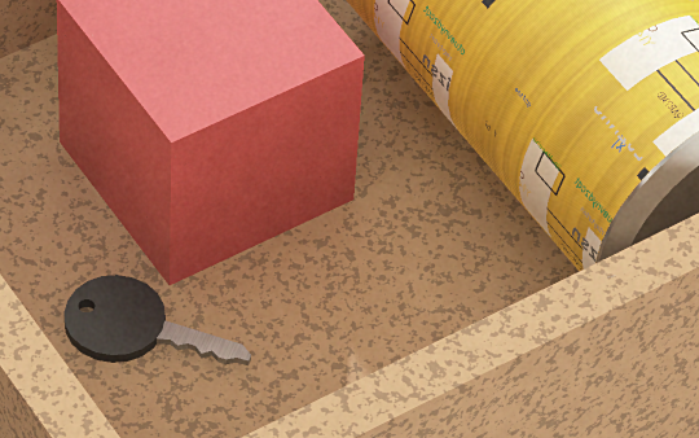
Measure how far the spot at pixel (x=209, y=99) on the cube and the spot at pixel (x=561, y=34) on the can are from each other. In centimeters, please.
About 8.4 cm.
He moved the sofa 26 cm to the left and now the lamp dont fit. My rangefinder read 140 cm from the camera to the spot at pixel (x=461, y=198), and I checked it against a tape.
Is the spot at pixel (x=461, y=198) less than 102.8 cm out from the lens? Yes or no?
No.
